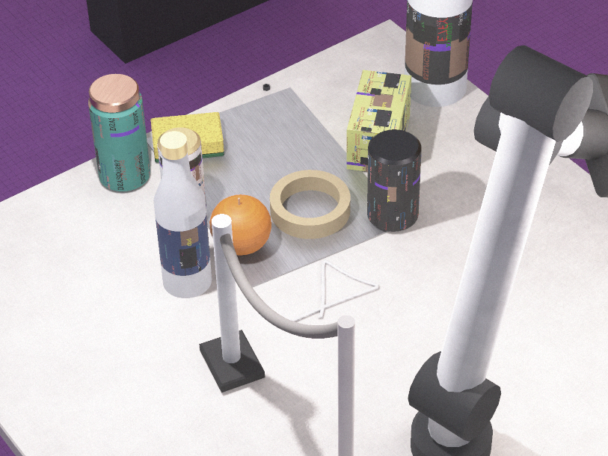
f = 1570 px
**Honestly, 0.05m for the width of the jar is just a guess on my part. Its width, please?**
I'd put it at 0.07m.

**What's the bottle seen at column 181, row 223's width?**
Something like 0.06m.

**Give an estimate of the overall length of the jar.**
0.16m or so.

